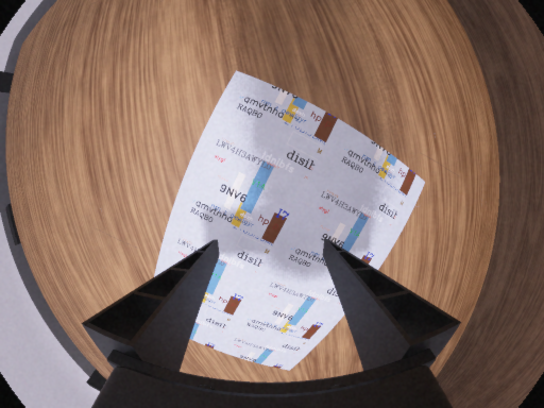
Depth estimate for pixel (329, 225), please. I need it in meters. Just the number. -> 0.169
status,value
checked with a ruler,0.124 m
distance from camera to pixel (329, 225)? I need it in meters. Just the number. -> 0.124
